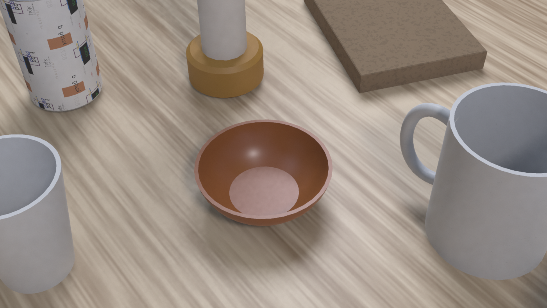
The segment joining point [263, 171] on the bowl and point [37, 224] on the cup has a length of 19 centimeters.
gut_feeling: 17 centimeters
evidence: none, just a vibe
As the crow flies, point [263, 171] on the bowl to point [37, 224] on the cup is 19 centimeters.
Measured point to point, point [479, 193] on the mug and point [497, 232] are 3 centimeters apart.
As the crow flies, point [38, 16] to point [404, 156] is 31 centimeters.
